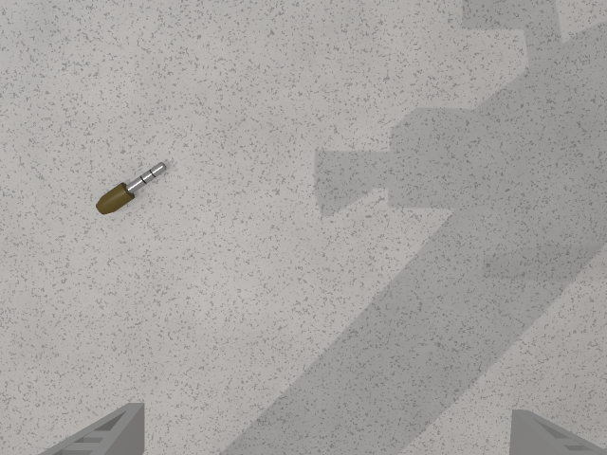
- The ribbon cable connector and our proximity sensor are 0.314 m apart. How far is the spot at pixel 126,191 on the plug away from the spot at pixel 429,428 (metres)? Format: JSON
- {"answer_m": 0.277}
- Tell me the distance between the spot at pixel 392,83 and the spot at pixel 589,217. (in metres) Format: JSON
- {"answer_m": 0.17}
